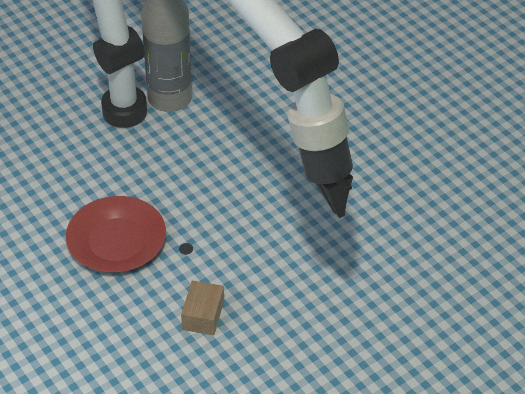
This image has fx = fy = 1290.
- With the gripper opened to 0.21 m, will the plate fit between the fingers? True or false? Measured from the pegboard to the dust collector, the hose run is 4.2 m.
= True.
